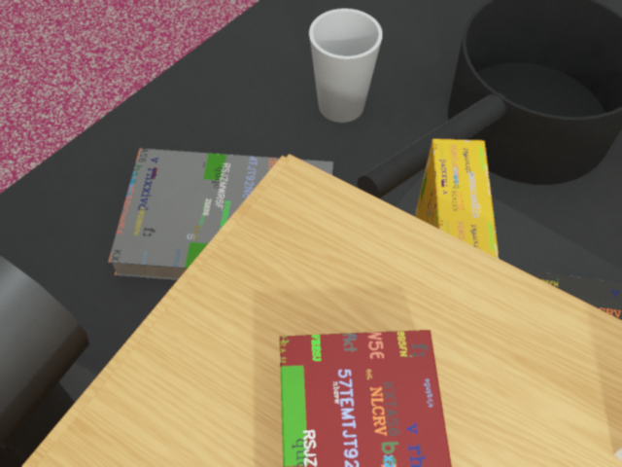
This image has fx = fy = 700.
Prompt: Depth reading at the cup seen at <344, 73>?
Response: Approx. 0.65 meters

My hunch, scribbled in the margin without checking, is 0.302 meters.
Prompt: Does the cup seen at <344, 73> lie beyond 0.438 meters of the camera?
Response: Yes

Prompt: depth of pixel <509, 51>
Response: Approx. 0.746 meters

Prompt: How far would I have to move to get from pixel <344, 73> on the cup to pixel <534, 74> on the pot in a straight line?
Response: Approx. 0.231 meters

